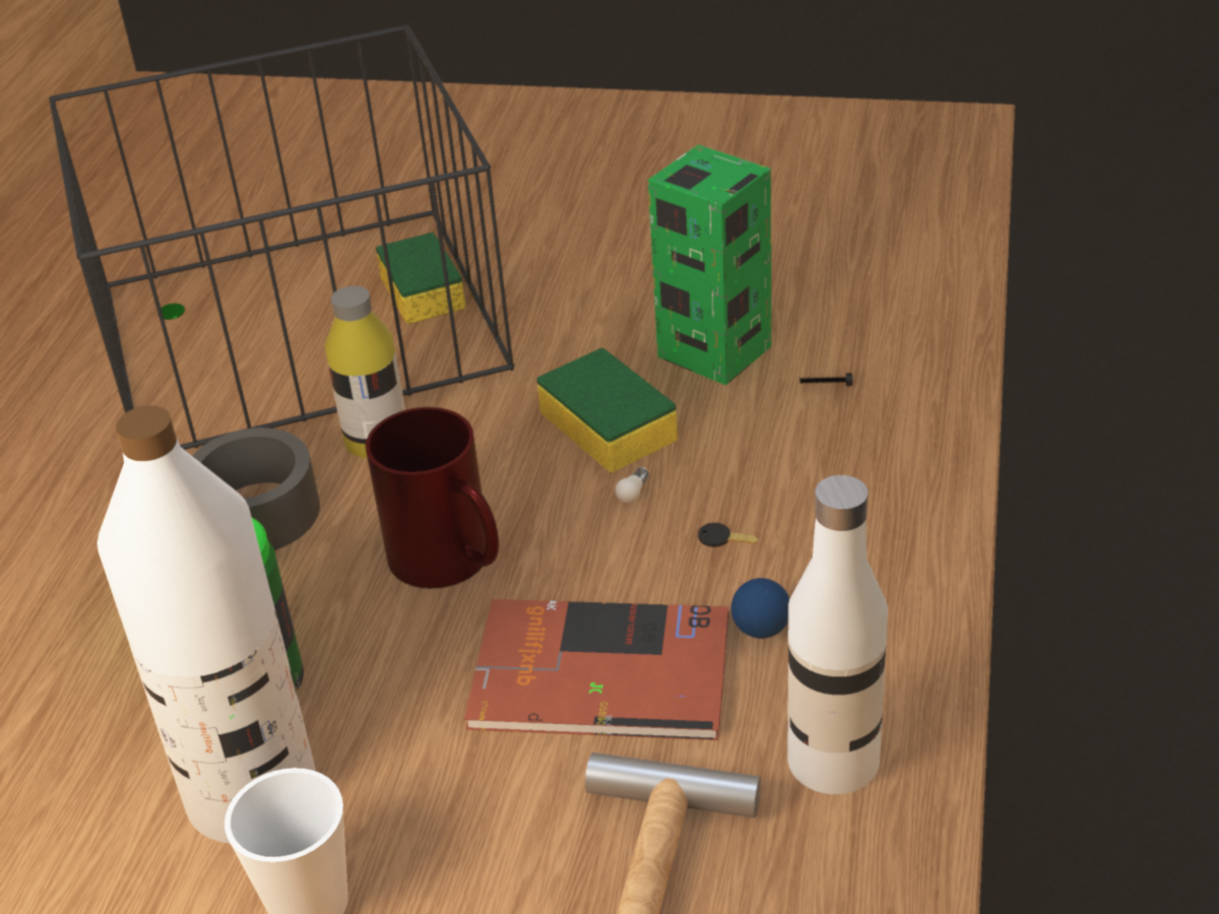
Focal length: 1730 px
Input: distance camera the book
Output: Around 1201 millimeters
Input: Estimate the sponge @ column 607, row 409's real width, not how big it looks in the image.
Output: Around 77 millimeters
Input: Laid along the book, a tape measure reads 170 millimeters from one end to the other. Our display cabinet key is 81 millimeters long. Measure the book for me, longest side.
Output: 170 millimeters
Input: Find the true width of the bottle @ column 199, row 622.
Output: Around 84 millimeters
